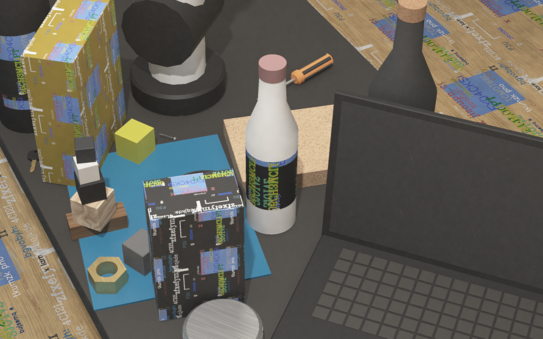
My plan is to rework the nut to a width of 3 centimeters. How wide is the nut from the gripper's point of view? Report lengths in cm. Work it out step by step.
Depth ~ 121.3 cm
Edge pixels: (88, 275), (127, 275)
Size in the image = 127 - 88 = 39 px
Focal length ~ 1080 px
Physical size = depth * size in the image / focal length = 121.3 * 39 / 1080 = 4.4 cm
